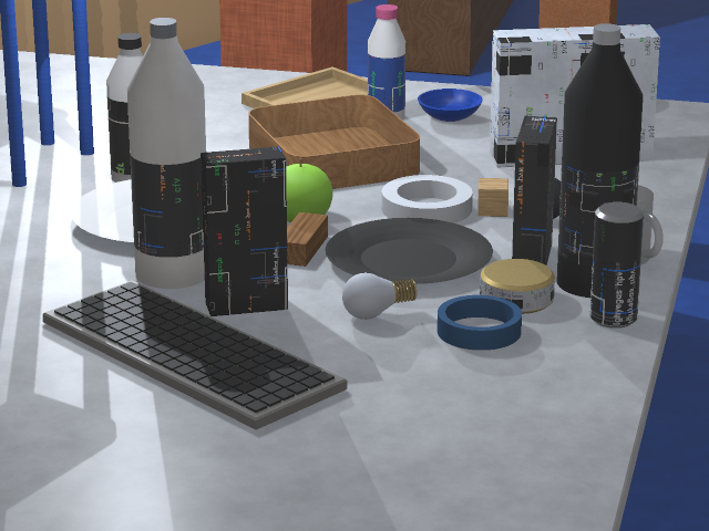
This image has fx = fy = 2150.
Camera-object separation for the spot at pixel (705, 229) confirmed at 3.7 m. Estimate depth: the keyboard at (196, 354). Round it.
about 2 m

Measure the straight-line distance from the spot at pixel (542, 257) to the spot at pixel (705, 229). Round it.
about 1.6 m

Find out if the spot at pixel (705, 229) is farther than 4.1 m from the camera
no

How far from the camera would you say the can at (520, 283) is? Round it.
about 2.1 m

